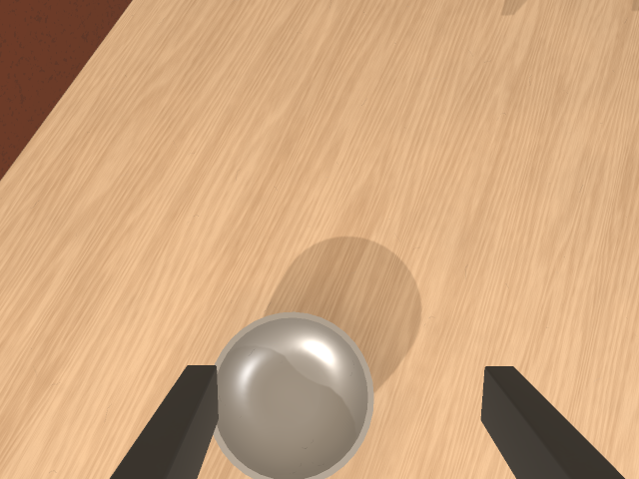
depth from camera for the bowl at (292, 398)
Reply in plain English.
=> 25.9 cm, roughly.
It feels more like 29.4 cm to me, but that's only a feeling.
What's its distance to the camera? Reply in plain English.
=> Somewhere near 25.9 cm.
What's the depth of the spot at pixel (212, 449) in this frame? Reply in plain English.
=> Somewhere near 25.3 cm.
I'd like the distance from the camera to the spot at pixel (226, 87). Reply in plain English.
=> Close to 32.4 cm.
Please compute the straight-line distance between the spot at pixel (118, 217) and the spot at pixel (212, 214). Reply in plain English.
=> Looks like 5.5 cm.
